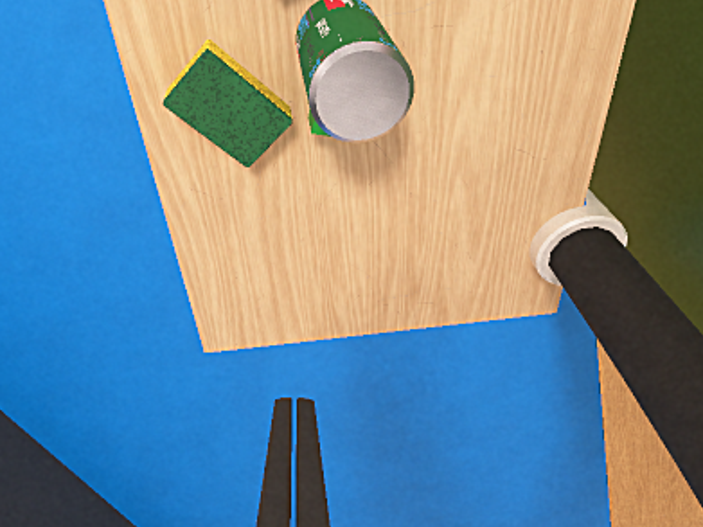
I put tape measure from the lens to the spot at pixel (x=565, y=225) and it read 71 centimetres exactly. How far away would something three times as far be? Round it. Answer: 213 centimetres
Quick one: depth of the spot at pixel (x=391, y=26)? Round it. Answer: 54 centimetres
